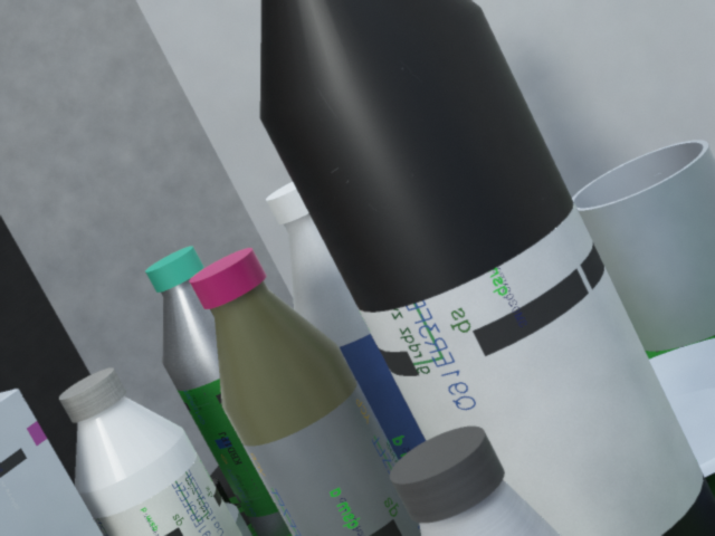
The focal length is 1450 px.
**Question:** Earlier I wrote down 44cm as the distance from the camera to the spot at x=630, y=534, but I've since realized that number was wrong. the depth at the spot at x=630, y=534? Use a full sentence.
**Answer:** The z-distance from the camera to the spot at x=630, y=534 is 51cm.

